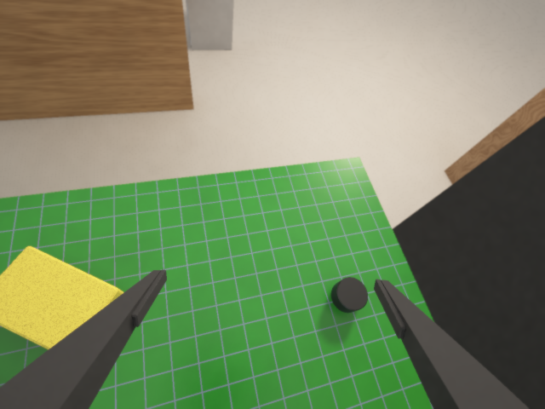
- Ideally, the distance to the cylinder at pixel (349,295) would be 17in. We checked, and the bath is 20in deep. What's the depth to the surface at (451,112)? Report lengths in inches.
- Around 72.3in.
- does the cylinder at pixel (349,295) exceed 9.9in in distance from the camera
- Yep.
